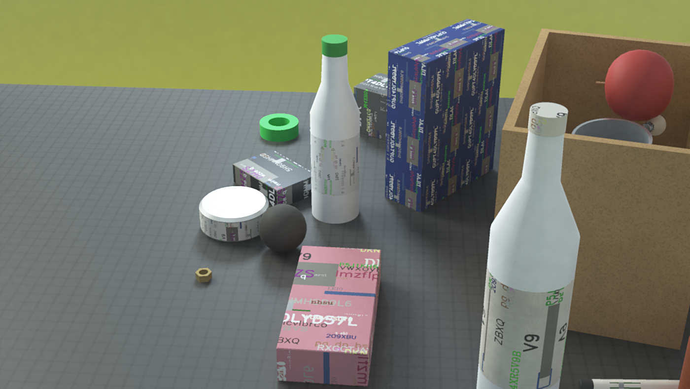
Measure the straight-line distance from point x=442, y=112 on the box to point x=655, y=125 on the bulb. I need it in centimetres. approx. 25.1 cm
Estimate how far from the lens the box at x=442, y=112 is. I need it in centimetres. approx. 118.5 cm
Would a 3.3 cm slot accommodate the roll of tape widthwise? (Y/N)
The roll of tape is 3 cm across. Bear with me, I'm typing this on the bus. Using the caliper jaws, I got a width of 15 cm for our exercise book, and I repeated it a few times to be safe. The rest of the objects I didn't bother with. Y
